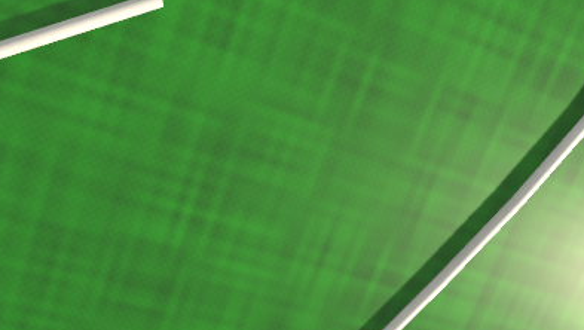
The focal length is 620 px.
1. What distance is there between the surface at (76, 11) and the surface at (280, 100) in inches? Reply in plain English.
They're about 2.5in apart.
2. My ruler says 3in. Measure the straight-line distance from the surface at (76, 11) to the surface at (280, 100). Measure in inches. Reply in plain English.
The stated value is 3in.
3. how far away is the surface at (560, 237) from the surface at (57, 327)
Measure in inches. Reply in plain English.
I get 8.3in.
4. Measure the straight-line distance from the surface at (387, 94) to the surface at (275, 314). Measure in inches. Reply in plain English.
Straight line: 3.7in.
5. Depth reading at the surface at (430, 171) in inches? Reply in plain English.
The depth is 10.1in.
